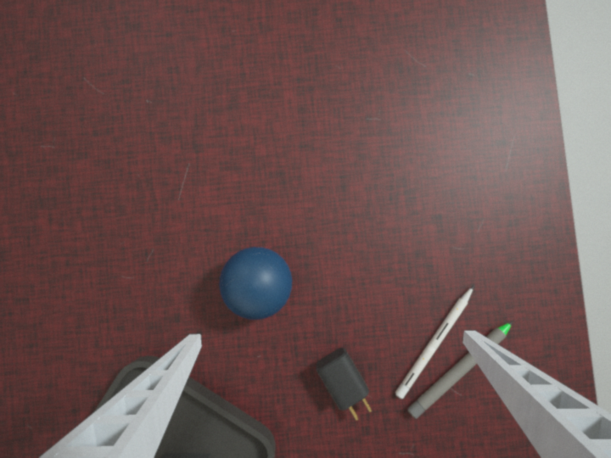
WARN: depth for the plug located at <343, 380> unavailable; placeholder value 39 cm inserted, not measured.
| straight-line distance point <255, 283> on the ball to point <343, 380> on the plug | 11 cm. |
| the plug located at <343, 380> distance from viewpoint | 28 cm. |
